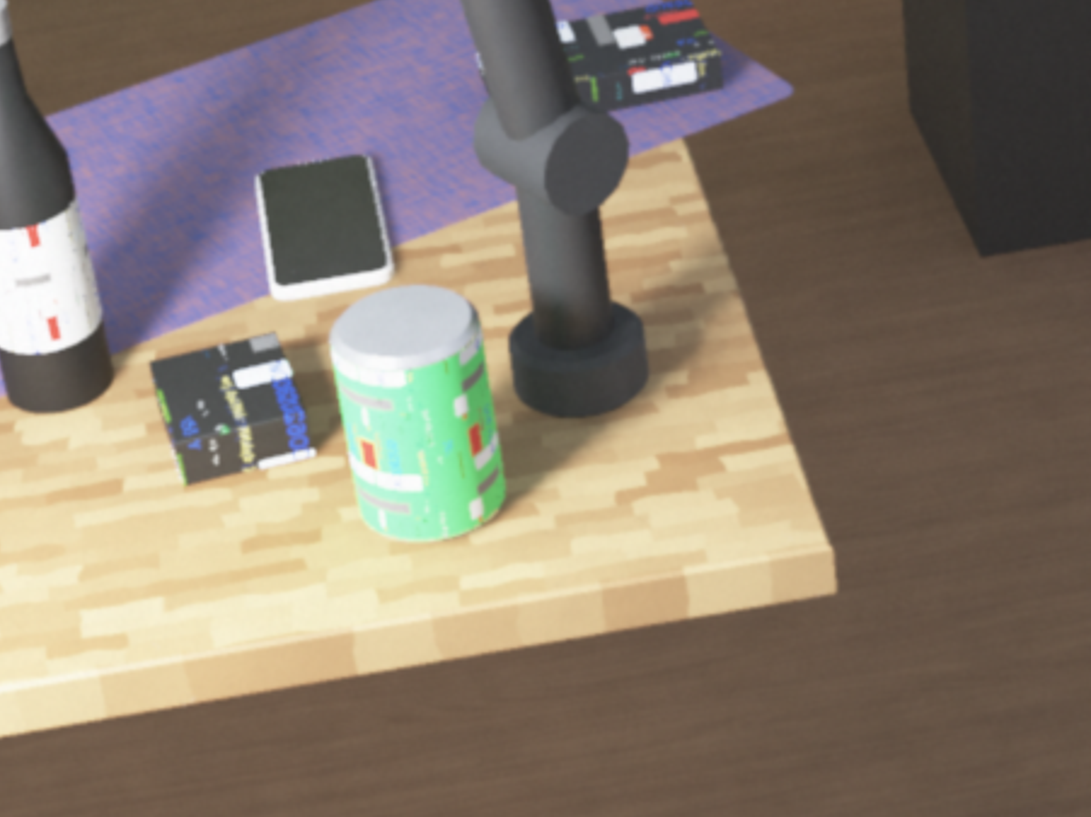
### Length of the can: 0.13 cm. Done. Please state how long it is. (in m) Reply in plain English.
0.13 cm can't be right. It looks like about 0.13 metres.

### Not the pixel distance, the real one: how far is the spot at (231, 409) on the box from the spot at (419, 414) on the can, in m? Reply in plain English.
That's roughly 0.16 metres.

